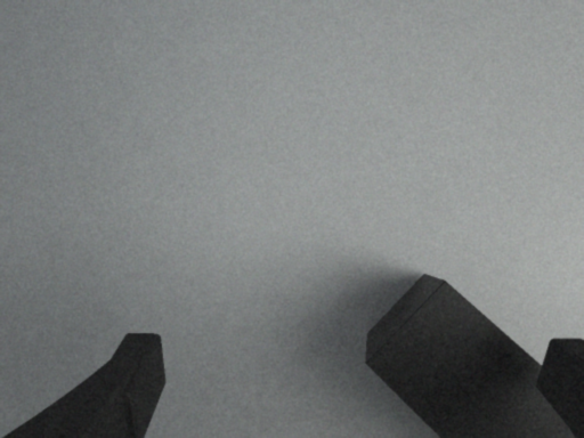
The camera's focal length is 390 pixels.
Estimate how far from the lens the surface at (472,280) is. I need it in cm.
18cm.
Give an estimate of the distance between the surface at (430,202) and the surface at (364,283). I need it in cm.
5.1cm.
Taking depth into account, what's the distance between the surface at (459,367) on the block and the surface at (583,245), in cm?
9.4cm.
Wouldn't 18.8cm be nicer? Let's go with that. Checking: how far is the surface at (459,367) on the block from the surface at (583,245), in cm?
9.4cm.
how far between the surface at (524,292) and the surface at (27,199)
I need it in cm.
27.6cm.
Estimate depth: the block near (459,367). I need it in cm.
12.8cm.
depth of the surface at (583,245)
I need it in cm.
17.2cm.
